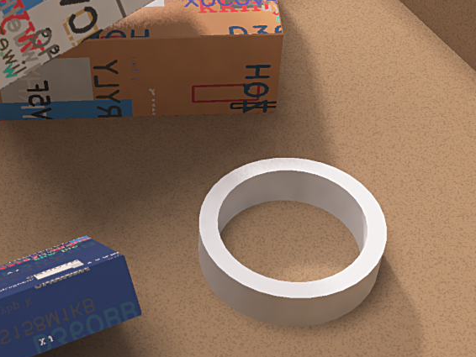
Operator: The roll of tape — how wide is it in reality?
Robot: 9.3 centimeters
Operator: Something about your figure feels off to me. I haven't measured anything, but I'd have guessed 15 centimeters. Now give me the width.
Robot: 9.3 centimeters
